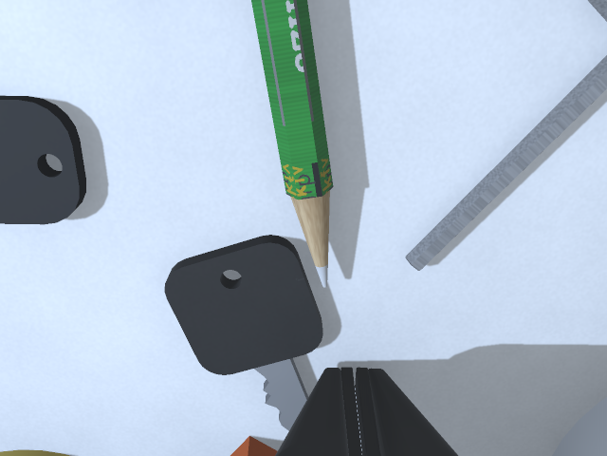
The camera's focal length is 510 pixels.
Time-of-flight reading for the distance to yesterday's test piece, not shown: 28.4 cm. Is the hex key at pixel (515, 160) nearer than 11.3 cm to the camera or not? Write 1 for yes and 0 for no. 1
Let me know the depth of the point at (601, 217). 9.3 cm
